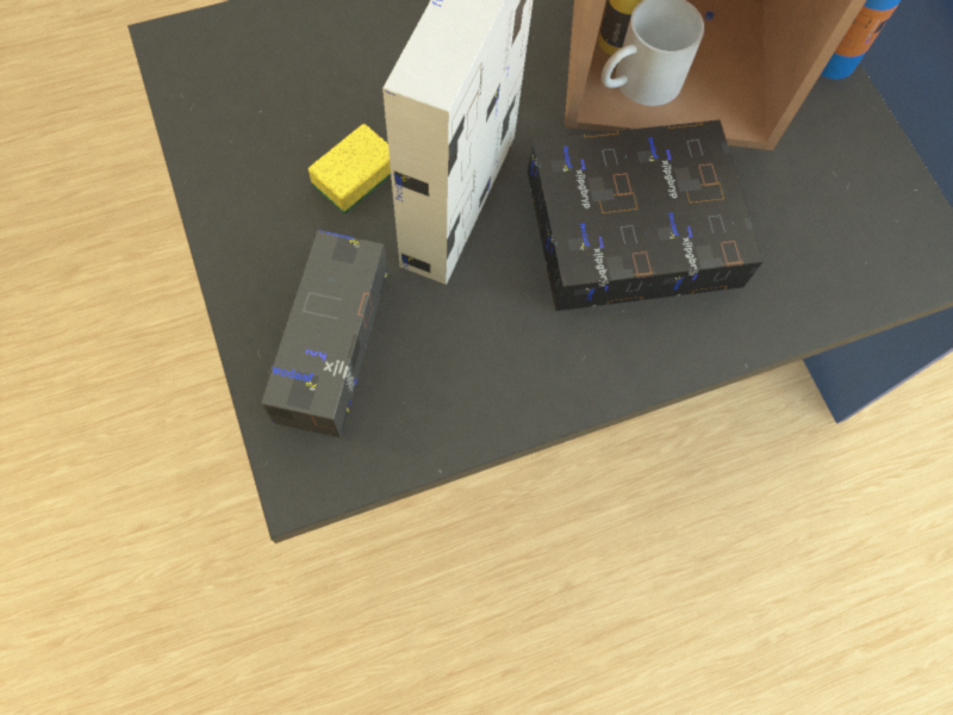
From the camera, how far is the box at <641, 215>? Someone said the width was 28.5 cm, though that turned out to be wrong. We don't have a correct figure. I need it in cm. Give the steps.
Real size ≈ 22.0 cm
Edges: (539, 226), (743, 200)
Apparent size = √((743 - 539)² + (226 - 200)²) = 206 px
Focal length ≈ 850 px
Distance = focal length × real size / apparent size = 850 × 22.0 / 206 = 90.8 cm
